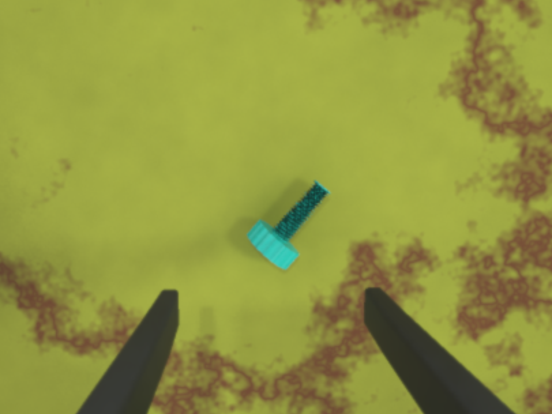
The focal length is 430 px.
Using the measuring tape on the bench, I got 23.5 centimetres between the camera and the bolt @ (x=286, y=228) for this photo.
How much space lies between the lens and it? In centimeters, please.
23.5
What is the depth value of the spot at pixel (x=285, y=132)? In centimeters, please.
24.4
